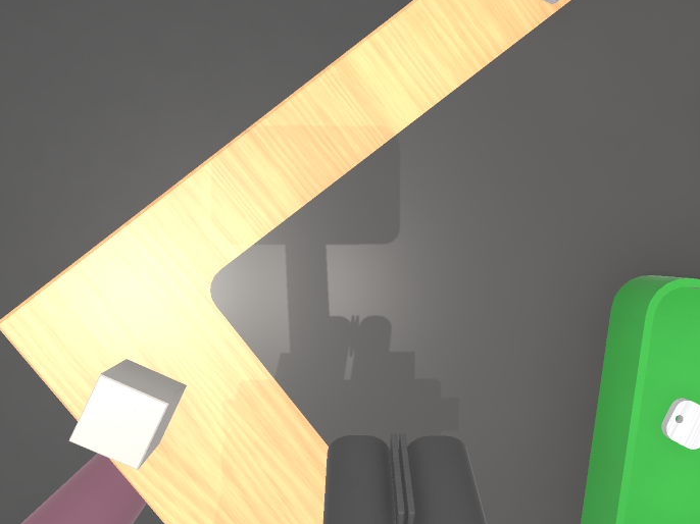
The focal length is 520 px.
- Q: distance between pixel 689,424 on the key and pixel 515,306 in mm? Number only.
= 100
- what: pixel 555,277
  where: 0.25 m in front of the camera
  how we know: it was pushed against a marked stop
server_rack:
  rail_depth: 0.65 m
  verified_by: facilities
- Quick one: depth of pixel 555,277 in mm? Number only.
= 250
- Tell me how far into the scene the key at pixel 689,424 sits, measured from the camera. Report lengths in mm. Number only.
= 249
